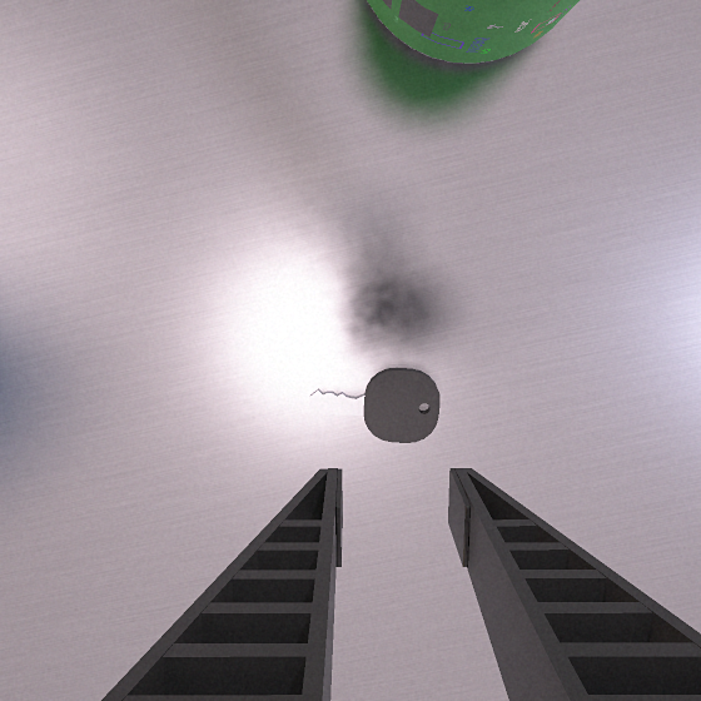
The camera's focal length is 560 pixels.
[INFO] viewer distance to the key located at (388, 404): 201 millimetres.
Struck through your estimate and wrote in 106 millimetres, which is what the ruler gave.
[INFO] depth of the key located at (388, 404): 106 millimetres.
